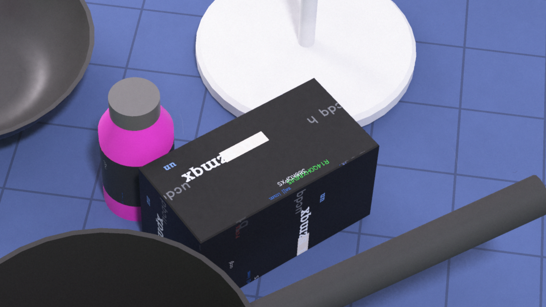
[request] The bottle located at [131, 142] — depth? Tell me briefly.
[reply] 86.1 centimetres.
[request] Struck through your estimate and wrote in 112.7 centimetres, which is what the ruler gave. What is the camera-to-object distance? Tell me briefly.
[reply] That's 112.7 centimetres.
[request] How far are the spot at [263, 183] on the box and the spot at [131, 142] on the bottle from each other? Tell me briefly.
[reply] Straight line: 10.6 centimetres.
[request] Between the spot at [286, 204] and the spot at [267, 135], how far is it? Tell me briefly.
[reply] I get 6 centimetres.
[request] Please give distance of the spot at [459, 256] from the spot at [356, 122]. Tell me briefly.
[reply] 13.9 centimetres
